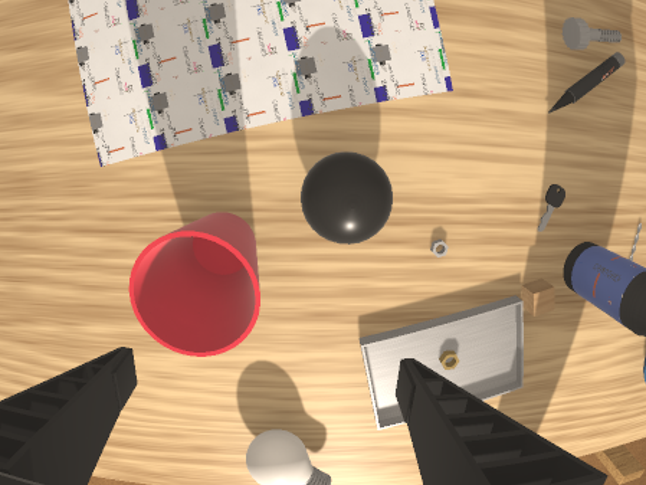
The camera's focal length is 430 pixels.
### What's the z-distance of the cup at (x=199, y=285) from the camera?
Looks like 32.1 cm.

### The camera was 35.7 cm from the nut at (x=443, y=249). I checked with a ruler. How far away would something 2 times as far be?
That would be 71.4 cm.

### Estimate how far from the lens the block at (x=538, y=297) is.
Depth: 35.5 cm.

